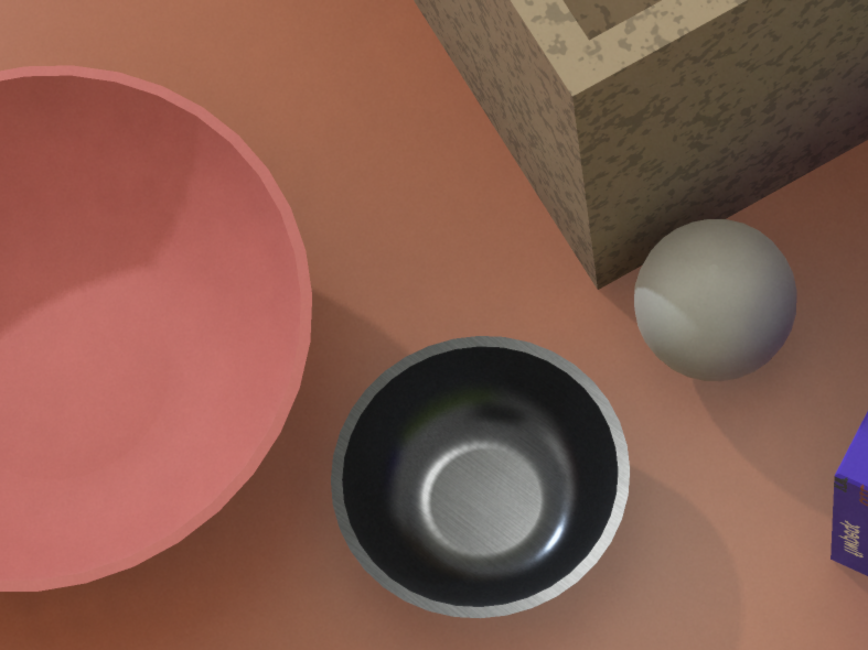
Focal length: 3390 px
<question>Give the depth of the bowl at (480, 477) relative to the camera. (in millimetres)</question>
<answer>904</answer>
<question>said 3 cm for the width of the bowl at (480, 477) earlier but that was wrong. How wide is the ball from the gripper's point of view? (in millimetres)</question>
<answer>42</answer>
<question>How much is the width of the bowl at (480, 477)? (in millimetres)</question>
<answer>77</answer>
